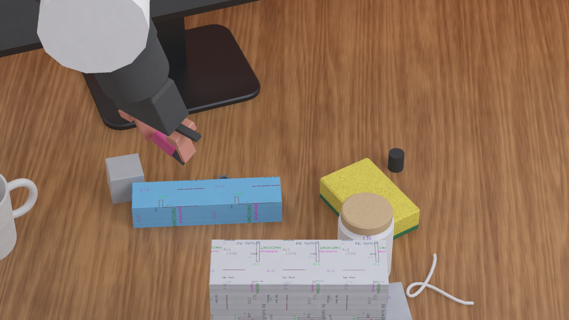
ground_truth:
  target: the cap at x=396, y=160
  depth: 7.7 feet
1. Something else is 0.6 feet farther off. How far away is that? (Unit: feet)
8.3 feet
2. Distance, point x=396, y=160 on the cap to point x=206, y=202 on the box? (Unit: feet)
1.1 feet
